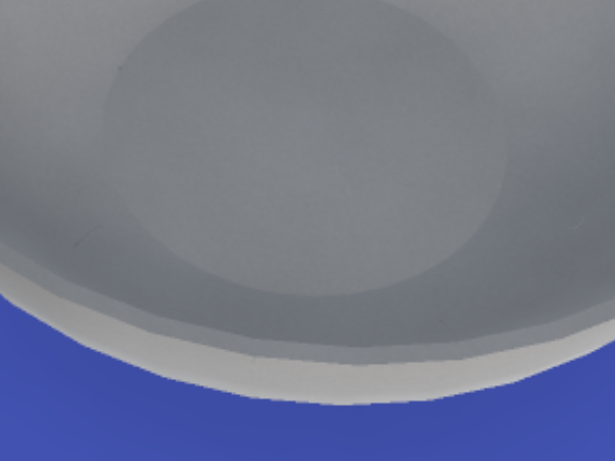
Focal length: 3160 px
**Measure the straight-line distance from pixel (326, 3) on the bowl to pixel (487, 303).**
About 2.7 inches apart.

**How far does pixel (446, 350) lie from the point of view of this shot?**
The depth is 17 inches.

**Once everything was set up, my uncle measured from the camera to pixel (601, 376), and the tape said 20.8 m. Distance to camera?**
It looks closer to 20.8 inches, so I'd double-check that 20.8 m.

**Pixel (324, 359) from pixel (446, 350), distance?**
~0.7 inches

